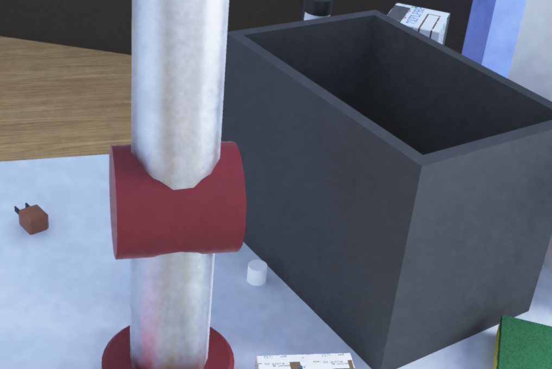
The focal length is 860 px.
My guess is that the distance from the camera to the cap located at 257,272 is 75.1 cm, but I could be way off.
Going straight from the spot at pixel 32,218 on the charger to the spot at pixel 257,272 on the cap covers 24.7 cm.
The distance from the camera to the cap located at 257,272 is 86.9 cm.
